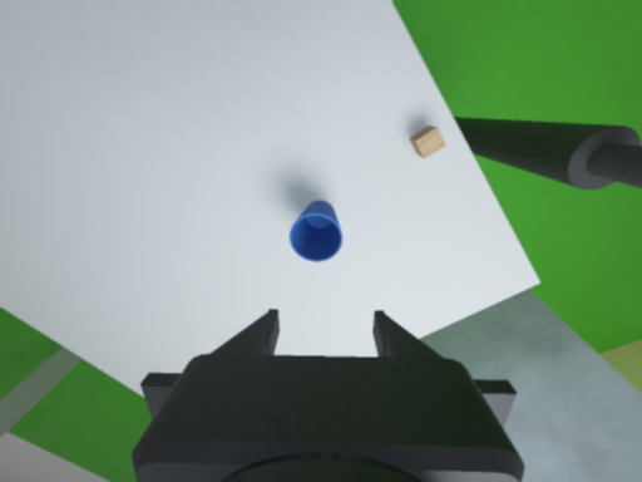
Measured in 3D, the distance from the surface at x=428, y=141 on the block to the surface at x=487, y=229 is 0.205 m.
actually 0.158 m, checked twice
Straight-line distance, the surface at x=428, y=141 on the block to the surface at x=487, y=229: 0.158 m.
